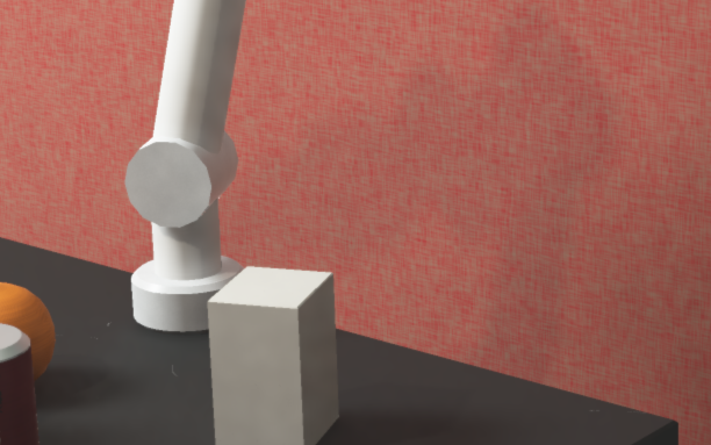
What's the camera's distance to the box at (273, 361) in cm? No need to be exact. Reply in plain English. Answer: 120 cm from the camera.
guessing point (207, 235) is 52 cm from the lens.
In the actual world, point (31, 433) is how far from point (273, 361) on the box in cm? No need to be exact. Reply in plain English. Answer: Around 19 cm.
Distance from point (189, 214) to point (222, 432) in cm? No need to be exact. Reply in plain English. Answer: Roughly 22 cm in a straight line.
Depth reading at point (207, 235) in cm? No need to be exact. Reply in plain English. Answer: I'd estimate 142 cm.
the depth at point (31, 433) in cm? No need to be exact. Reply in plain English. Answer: Roughly 105 cm from the viewpoint.
